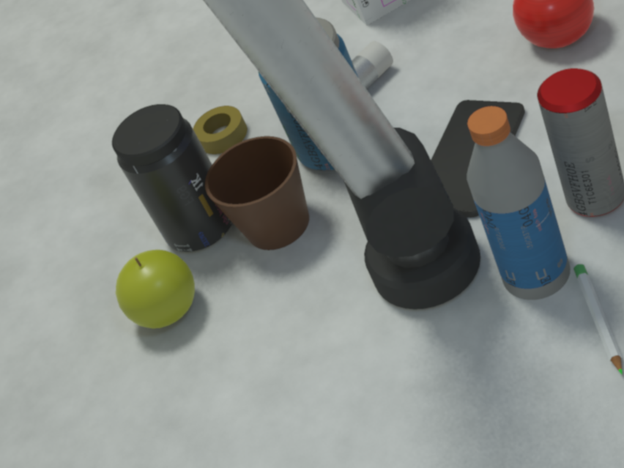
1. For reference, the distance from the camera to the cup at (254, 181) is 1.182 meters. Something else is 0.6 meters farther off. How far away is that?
1.782 meters
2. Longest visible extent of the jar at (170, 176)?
0.15 meters
